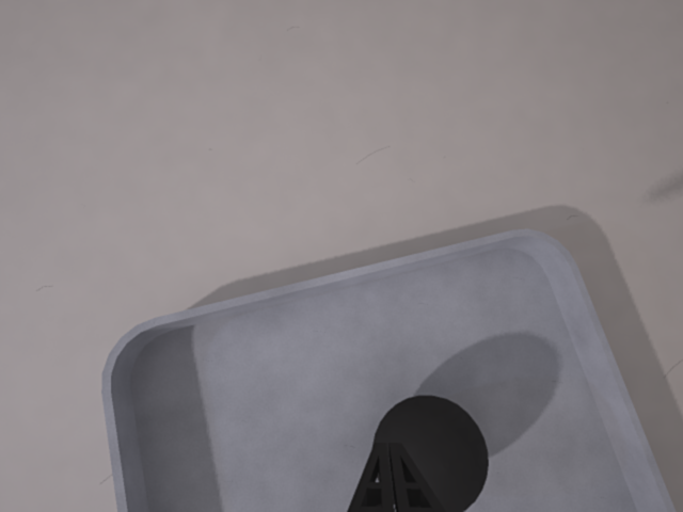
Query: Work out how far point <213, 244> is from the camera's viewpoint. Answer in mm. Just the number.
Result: 320
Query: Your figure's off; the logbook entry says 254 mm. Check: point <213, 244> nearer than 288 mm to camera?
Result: yes
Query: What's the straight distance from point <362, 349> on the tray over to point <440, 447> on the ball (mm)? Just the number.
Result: 72
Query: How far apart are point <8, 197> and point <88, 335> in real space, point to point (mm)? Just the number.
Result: 93
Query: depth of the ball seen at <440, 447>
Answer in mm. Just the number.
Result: 183
